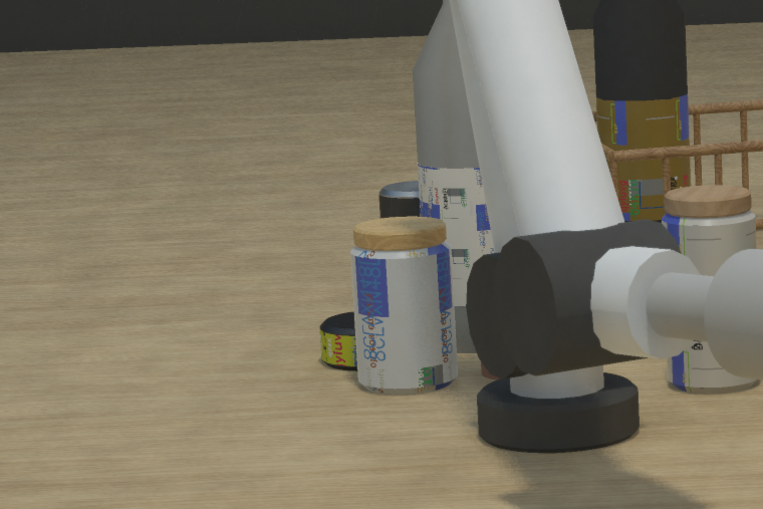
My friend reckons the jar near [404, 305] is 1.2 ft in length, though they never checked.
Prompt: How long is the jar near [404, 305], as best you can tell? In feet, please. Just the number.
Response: 0.5

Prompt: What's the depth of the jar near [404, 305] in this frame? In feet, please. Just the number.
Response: 7.2

